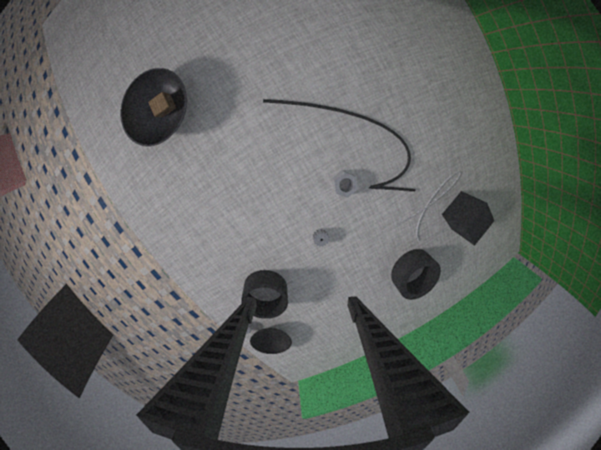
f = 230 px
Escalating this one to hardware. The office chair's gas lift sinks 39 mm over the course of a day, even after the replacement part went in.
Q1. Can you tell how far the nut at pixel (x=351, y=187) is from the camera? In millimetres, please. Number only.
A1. 381

